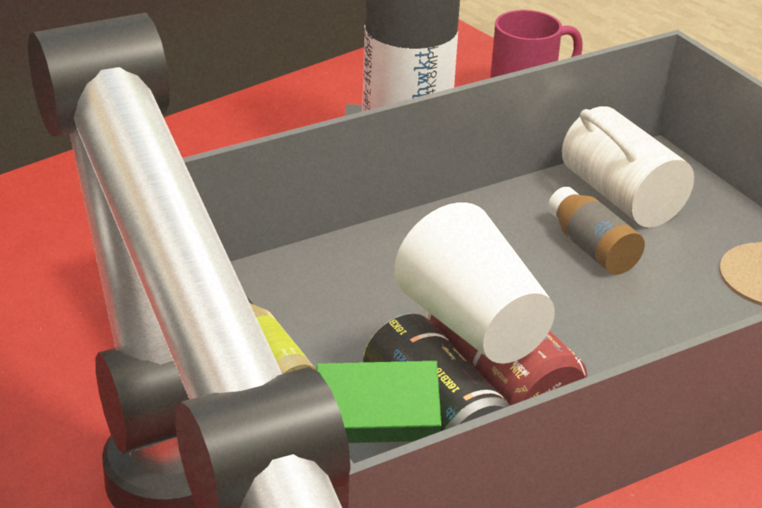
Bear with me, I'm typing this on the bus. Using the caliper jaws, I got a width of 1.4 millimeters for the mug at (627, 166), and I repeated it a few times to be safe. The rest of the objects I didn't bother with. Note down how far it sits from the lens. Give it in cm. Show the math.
1.4 millimeters can't be right, so I'll go by the picture.
Actual size ≈ 7.0 cm
Endpoints: (605, 196), (649, 135)
Size in pixels = sqrt((649 - 605)^2 + (196 - 135)^2) = 75 px
Focal length ≈ 1450 px
Depth = focal length * actual size / size in pixels = 1450 * 7.0 / 75 = 135.3 cm
